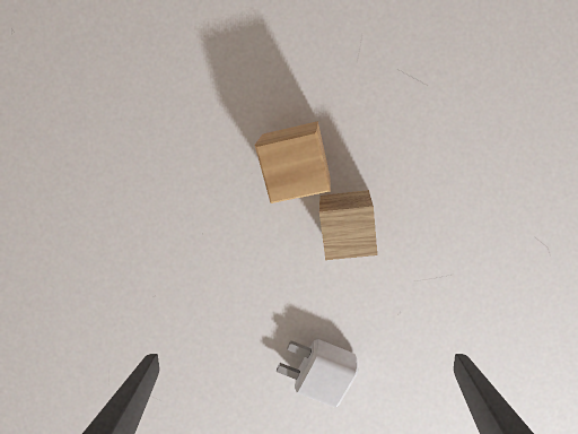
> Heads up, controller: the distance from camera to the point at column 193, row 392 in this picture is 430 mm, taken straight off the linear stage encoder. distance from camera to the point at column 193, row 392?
430 mm
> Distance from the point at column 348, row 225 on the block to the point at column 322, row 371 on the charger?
135 mm
